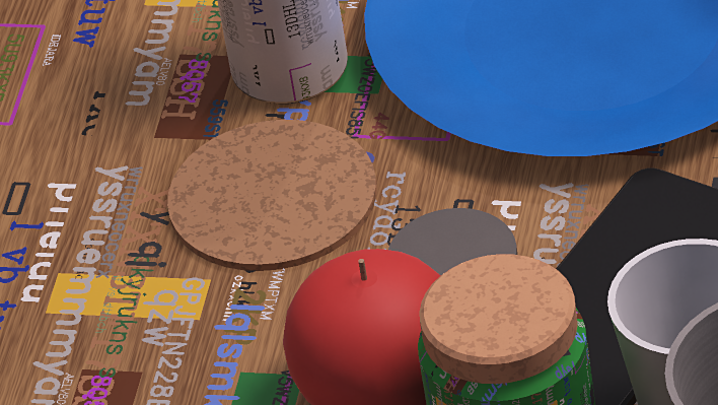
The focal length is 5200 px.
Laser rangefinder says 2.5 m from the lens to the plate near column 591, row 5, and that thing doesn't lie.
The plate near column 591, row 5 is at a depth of 2.5 m.
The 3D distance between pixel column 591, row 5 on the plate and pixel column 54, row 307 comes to 0.31 m.
